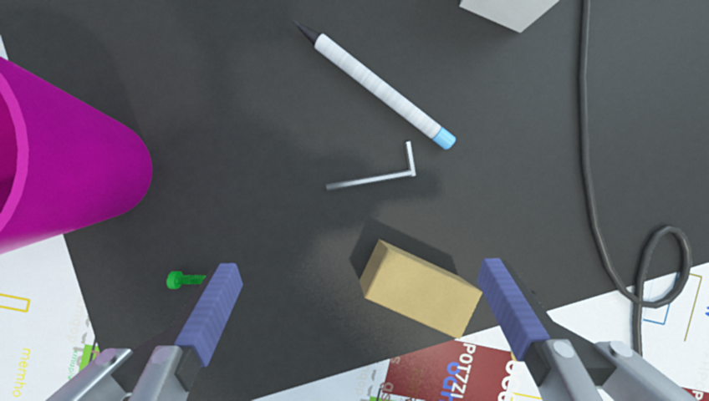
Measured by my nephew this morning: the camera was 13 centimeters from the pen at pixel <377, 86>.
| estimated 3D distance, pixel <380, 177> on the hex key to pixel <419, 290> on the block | 5 centimeters |
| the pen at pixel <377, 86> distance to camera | 13 centimeters |
